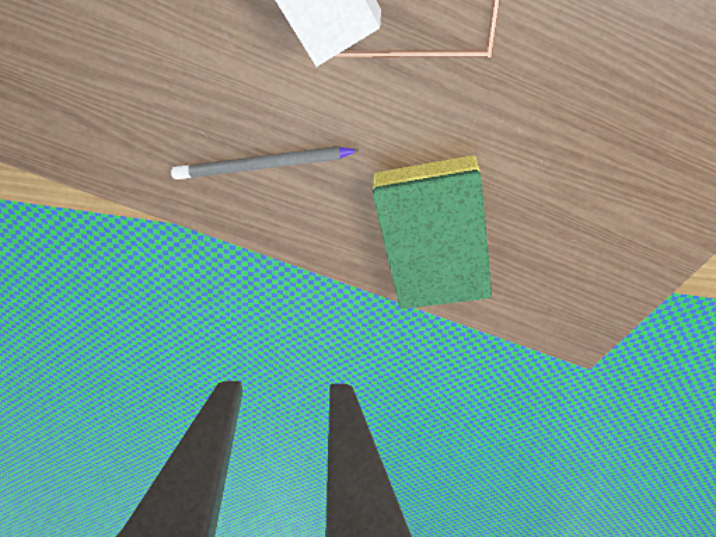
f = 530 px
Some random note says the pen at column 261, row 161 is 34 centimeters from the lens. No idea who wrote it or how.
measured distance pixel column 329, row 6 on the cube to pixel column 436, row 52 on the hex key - 7 centimeters.
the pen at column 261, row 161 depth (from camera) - 32 centimeters.
